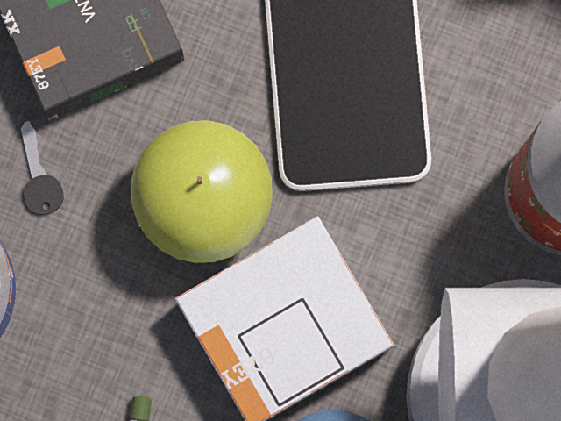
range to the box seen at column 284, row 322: 41.2 inches
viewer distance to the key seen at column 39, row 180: 42.5 inches
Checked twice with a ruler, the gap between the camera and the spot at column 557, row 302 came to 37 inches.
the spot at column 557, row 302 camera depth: 37 inches
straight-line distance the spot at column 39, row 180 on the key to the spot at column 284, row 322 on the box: 5.8 inches
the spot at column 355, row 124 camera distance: 42.8 inches
